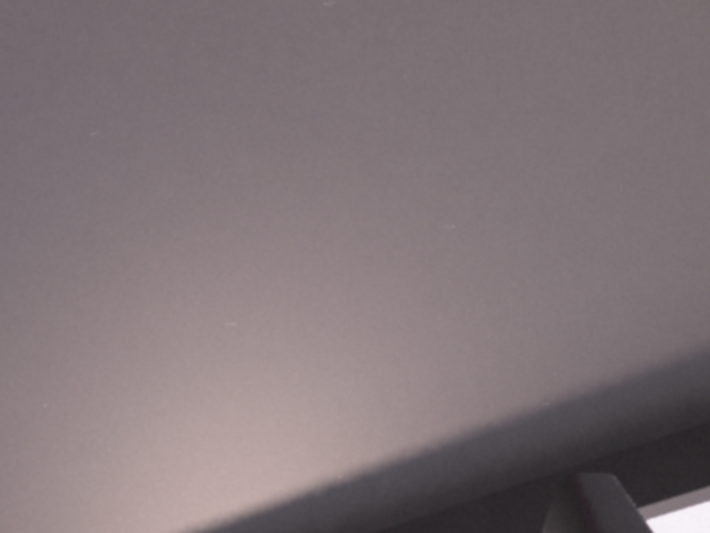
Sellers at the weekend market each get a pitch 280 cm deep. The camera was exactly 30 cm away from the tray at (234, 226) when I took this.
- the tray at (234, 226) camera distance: 30 cm
